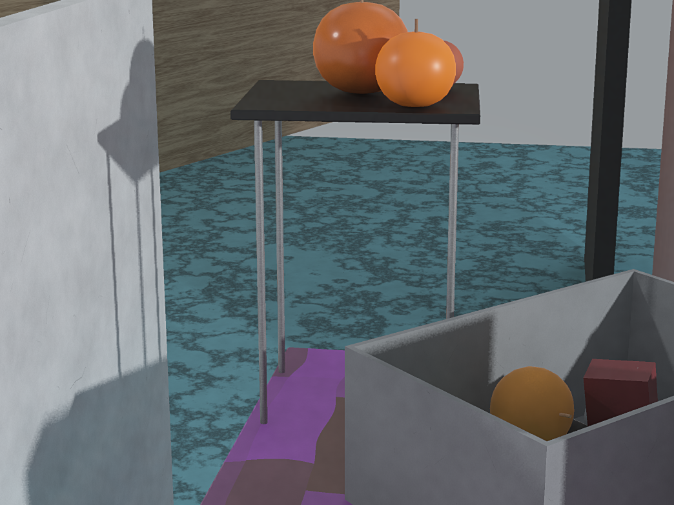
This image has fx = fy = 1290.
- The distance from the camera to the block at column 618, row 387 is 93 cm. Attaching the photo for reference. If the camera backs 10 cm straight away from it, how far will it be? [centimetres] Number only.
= 103
